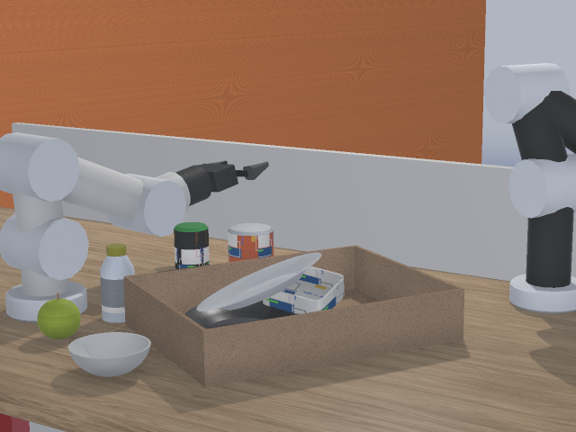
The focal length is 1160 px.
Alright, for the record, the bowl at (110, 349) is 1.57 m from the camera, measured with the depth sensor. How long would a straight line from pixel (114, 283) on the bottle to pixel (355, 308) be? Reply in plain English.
0.39 m
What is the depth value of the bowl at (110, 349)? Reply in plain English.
1.57 m from the camera.
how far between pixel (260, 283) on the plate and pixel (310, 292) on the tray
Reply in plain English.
I get 0.08 m.
